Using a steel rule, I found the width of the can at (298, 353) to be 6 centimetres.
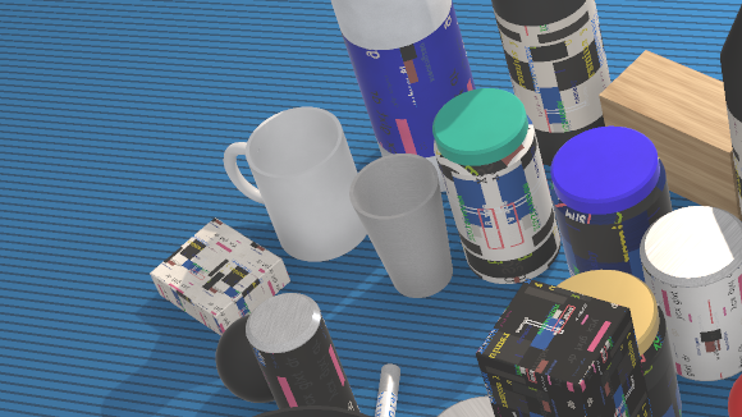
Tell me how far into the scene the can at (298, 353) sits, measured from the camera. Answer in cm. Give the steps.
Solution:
True size ≈ 6.0 cm (given)
Edge pixels: (263, 374), (333, 346)
Size in the image = √((333 − 263)² + (374 − 346)²) = 75 px
Focal length ≈ 1910 px
Depth = focal length × true size ÷ size in the image = 1910 × 6.0 ÷ 75 = 152.8 cm
